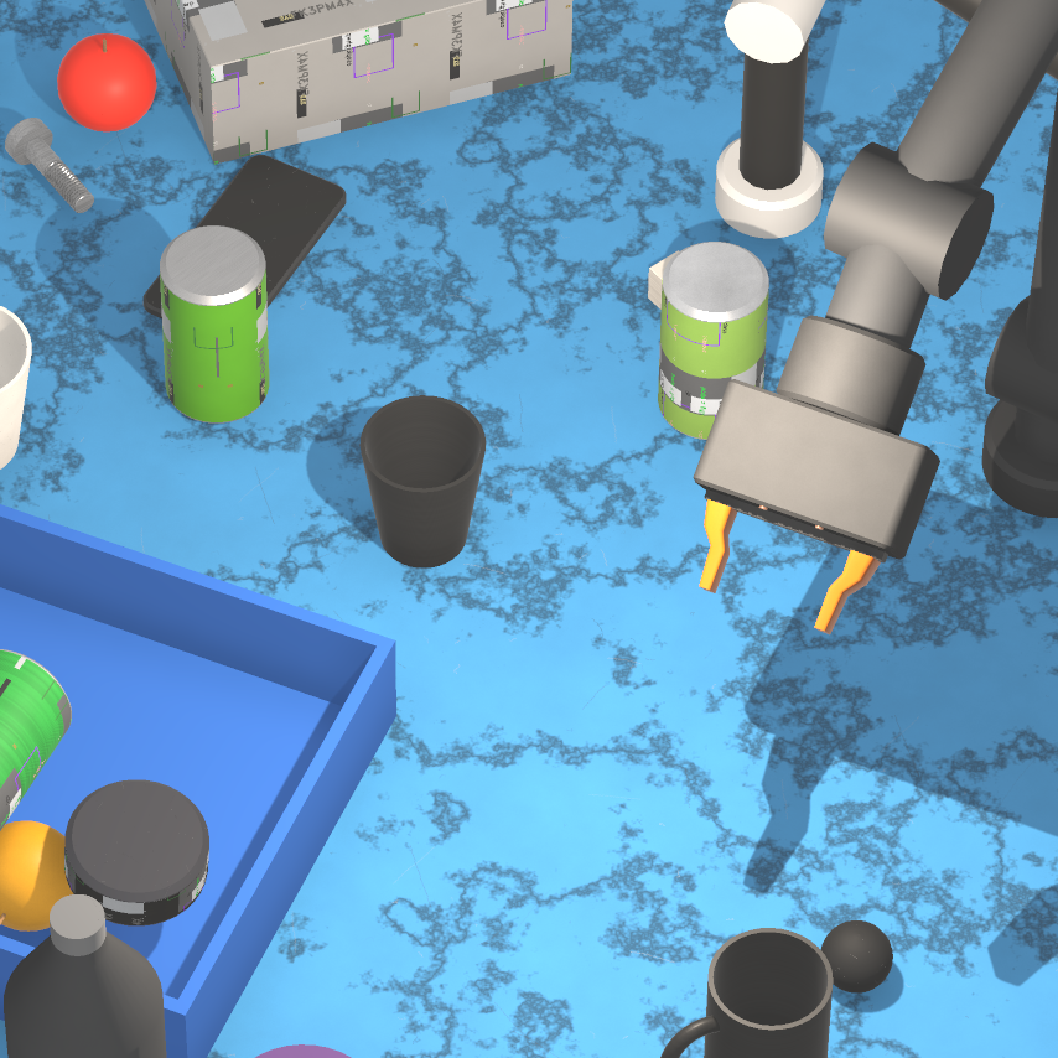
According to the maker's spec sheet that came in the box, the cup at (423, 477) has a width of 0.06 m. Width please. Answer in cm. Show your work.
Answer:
Real size ≈ 6.0 cm (your figure)
No estimate is needed, so the answer is 6.0 cm.
